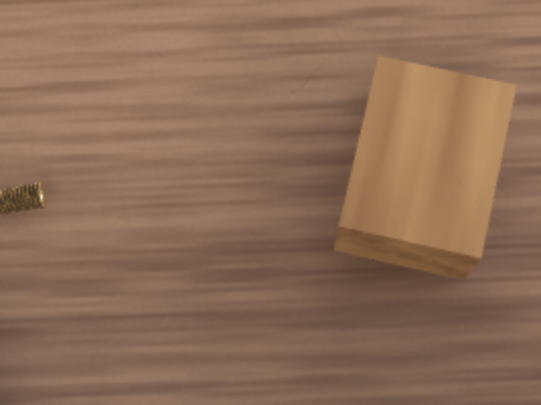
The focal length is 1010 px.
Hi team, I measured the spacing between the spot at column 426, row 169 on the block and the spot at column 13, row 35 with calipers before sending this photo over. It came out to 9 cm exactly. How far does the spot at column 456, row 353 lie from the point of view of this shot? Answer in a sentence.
The spot at column 456, row 353 sits 19.1 cm from the camera.
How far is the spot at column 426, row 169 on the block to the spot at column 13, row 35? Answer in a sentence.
Taking depth into account, the spot at column 426, row 169 on the block and the spot at column 13, row 35 are 9 cm apart.
